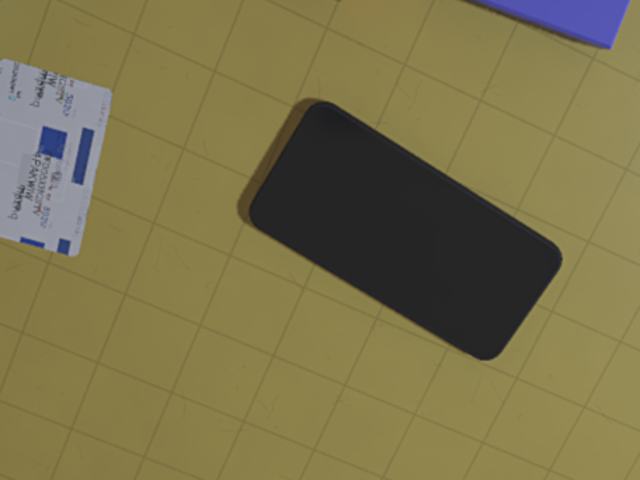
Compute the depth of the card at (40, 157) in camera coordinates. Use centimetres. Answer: Seen from the camera, the card at (40, 157) lies at a depth of 43.6 cm.
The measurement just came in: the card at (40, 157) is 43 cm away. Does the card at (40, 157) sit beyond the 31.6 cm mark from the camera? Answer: Yes.
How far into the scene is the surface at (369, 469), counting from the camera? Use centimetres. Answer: The distance from the camera to the surface at (369, 469) is 45.9 cm.
